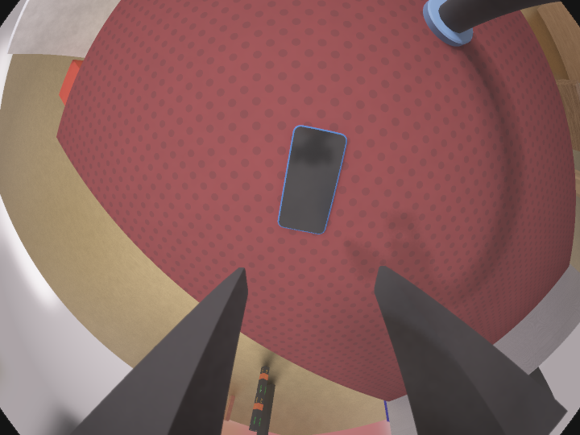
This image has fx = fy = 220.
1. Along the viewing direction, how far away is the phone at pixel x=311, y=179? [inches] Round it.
approximately 12 inches
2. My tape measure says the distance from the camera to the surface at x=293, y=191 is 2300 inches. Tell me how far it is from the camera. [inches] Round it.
About 12 inches, going by the photo. Is 2300 inches a typo?
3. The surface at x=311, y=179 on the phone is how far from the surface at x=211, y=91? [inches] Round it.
approximately 8 inches
